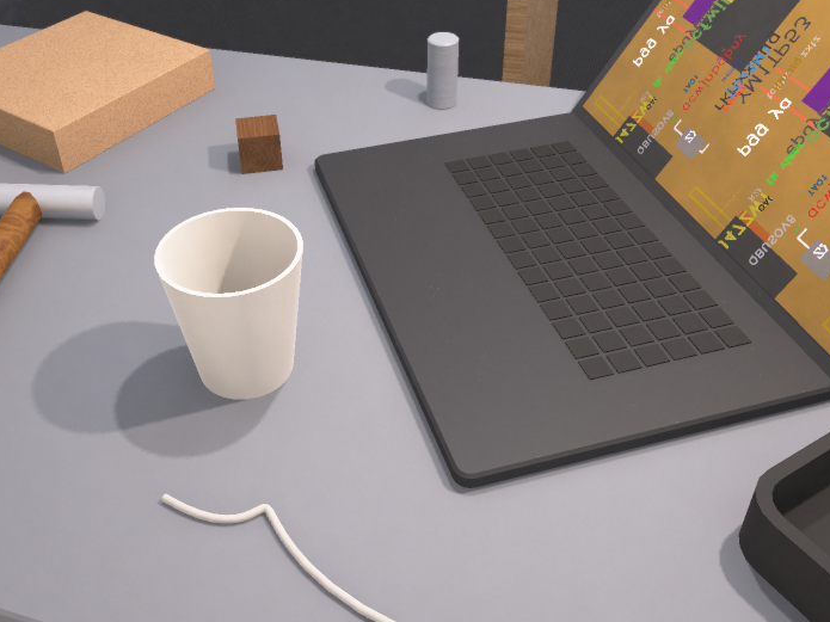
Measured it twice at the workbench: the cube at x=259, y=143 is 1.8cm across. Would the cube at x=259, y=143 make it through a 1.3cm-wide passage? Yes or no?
no
